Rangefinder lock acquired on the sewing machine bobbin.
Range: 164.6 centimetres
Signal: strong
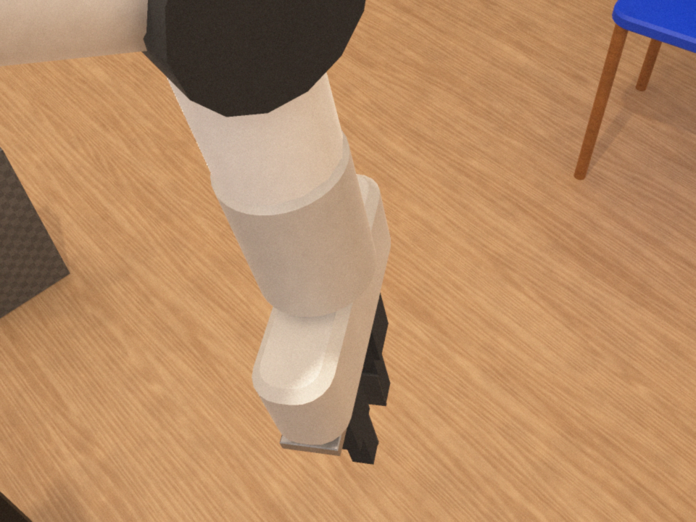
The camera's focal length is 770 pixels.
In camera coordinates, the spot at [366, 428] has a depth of 36.2 centimetres.
